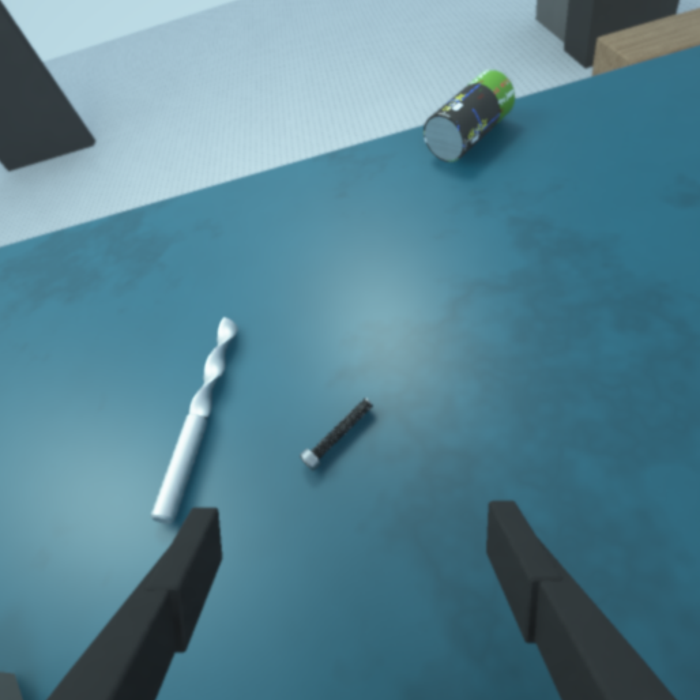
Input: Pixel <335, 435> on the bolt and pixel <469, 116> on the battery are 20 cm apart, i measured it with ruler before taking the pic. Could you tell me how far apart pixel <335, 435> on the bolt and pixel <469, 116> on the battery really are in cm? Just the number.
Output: 20
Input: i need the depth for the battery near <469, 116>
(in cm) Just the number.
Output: 26.9
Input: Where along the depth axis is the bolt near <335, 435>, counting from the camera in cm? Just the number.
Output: 18.5
